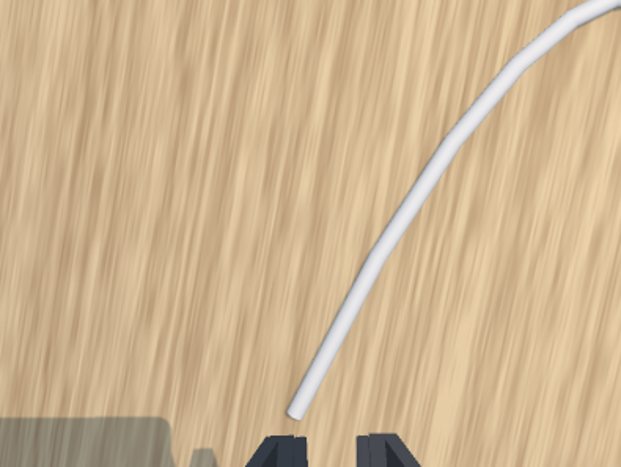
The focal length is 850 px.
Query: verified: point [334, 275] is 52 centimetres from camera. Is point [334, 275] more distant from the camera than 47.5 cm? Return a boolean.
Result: True
